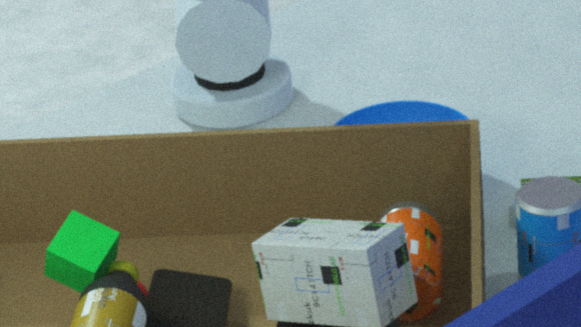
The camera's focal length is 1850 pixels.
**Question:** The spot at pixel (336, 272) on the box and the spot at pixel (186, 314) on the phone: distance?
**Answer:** 0.6 feet

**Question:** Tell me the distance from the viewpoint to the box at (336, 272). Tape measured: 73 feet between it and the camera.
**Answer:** I think there's been a mix-up: it looks like 5.2 feet, not 73 feet.

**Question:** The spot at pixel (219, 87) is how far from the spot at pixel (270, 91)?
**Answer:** 0.2 feet

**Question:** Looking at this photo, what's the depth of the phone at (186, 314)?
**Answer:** 5.6 feet

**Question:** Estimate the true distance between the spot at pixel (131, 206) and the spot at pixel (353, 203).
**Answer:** 0.7 feet

